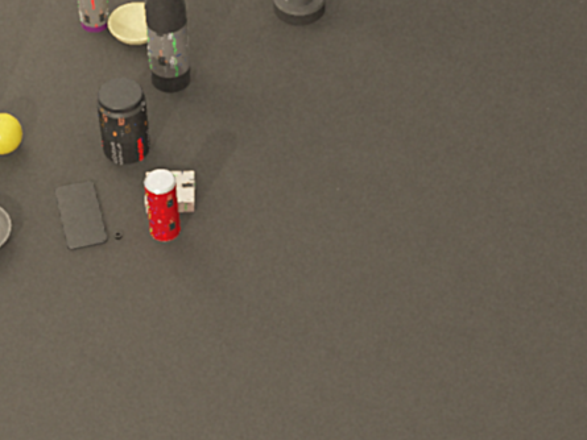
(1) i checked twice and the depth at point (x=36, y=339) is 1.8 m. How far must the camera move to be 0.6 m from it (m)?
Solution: 1.2
